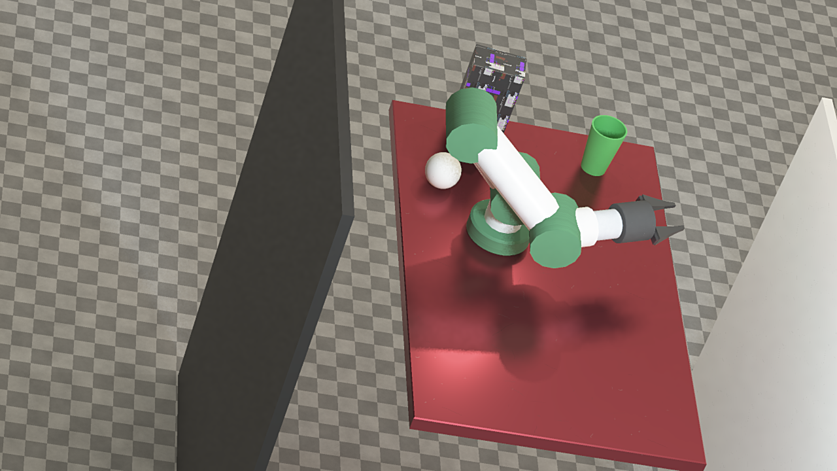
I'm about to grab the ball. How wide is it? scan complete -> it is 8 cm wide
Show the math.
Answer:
True size ~ 8.0 cm (given)
So the width is 8.0 cm.
